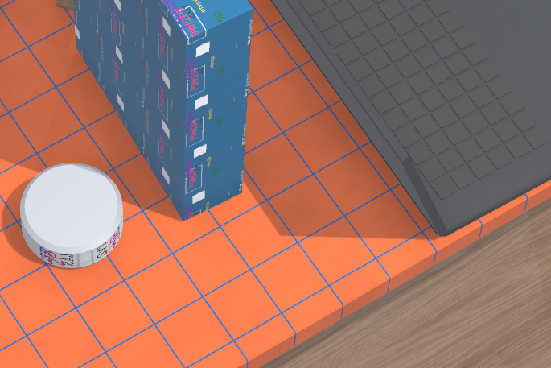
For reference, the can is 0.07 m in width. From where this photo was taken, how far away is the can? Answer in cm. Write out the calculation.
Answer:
Actual size ≈ 7.0 cm, as given
Edges: (20, 215), (122, 215)
Apparent size = 122 − 20 = 102 px
Focal length ≈ 2610 px
Depth = focal length × actual size ÷ apparent size = 2610 × 7.0 ÷ 102 = 179.1 cm
